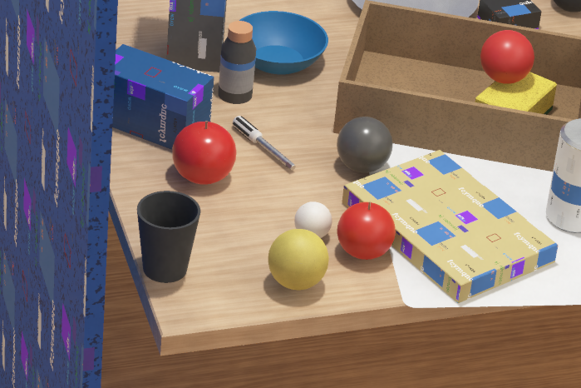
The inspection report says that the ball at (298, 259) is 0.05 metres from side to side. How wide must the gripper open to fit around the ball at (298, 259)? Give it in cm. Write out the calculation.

Physical size = 5.0 cm (as stated)
Answer: 5.0 cm
